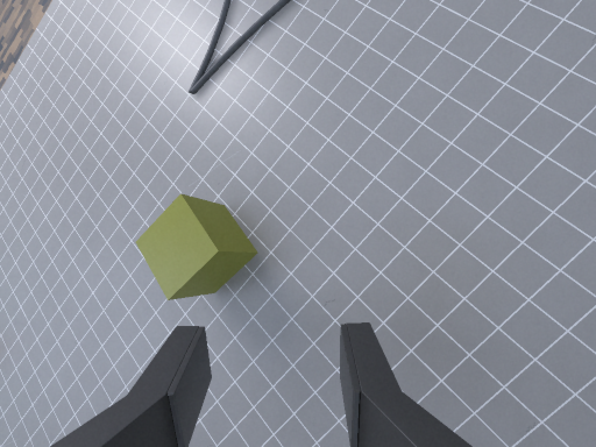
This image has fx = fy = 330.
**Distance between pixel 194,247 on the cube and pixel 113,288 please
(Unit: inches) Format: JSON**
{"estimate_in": 3.9}

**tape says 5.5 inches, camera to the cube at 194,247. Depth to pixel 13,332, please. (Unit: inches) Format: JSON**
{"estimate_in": 9.2}

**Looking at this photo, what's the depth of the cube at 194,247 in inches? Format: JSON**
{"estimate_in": 5.5}

